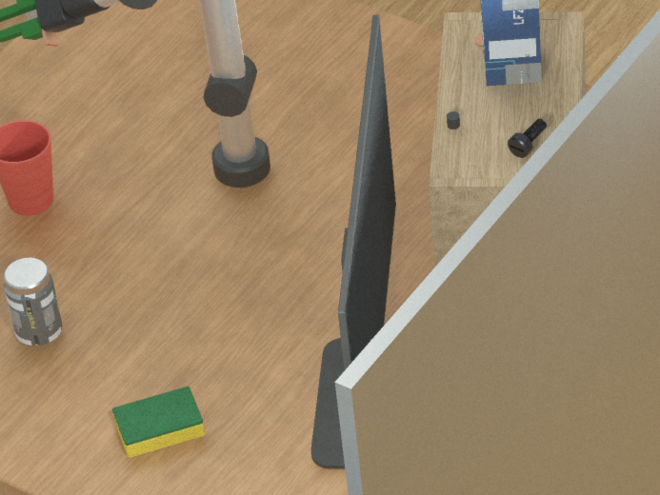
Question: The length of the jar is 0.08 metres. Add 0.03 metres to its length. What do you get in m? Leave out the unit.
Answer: 0.11

